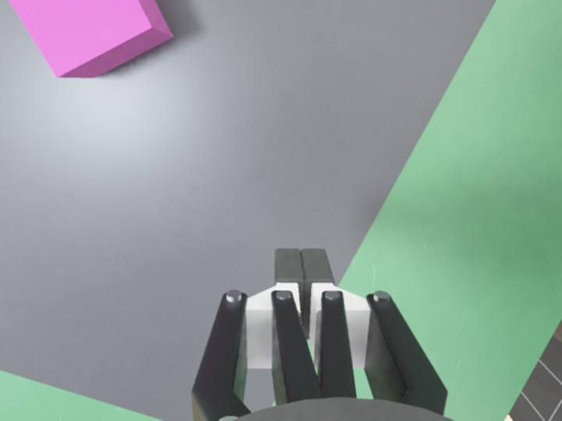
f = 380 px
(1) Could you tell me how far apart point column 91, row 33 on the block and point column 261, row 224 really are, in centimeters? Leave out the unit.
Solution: 13.7
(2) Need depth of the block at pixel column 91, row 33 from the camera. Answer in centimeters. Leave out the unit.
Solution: 17.1
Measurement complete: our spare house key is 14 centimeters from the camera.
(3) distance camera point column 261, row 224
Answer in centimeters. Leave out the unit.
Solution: 24.4
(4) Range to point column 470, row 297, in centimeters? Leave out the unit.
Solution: 26.4
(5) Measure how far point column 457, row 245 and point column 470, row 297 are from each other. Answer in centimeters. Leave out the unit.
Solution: 4.2
